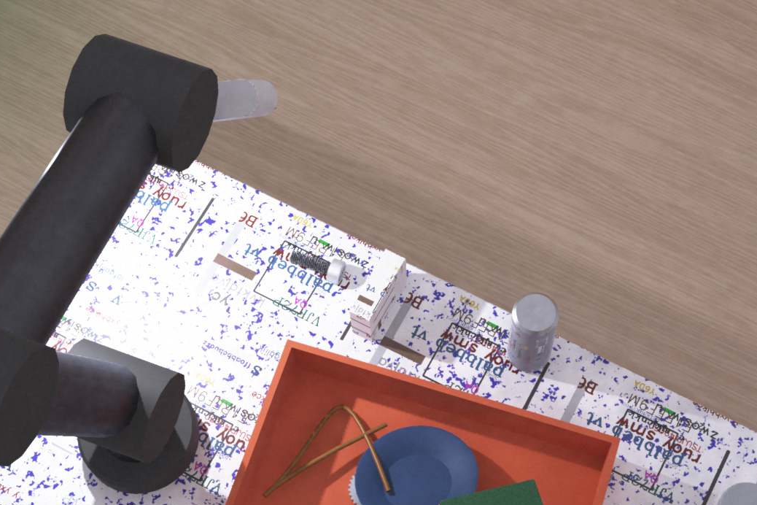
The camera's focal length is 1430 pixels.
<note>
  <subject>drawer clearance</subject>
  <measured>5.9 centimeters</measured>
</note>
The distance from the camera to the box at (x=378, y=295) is 168 centimeters.
